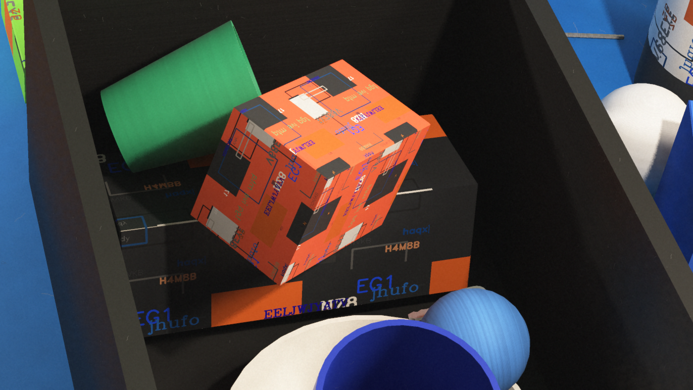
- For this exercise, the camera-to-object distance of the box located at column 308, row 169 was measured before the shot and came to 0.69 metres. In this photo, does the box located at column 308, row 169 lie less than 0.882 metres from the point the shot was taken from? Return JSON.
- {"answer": true}
